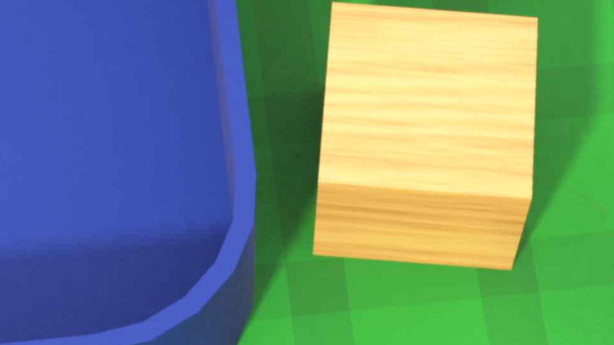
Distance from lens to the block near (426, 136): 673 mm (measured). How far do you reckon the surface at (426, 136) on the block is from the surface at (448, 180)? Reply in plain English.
The 3D distance between the surface at (426, 136) on the block and the surface at (448, 180) comes to 16 mm.
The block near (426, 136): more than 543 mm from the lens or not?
yes
